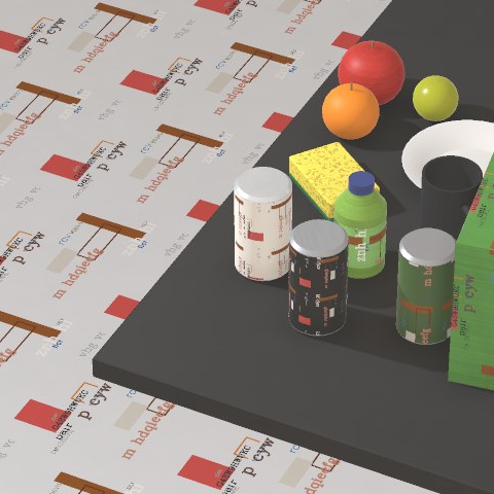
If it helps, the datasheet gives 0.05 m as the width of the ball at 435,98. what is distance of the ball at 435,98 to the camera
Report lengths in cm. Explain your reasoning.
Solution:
True size ≈ 5.0 cm (as stated)
Edge pixels: (419, 114), (451, 82)
Size in the image = √((451 - 419)² + (114 - 82)²) = 45 px
Focal length ≈ 2810 px
Distance = focal length · true size / size in the image = 2810 · 5.0 / 45 = 312.2 cm
